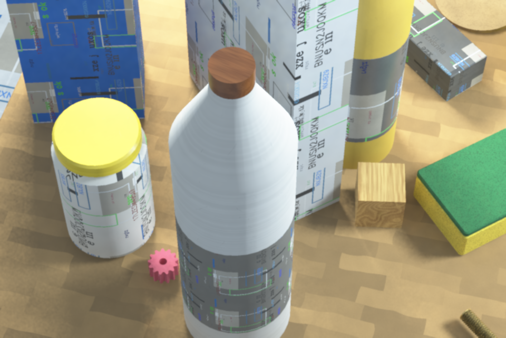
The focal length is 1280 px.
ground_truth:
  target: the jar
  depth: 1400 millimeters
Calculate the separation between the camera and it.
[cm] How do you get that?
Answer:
Depth: about 140.0 cm (from the question)
Answer: 140.0 cm
